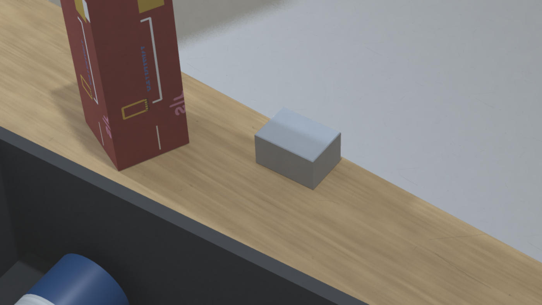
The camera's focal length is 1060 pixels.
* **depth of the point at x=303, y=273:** 604mm
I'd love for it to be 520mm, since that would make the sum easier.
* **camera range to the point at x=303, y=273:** 604mm
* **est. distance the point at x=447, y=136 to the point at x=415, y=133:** 64mm
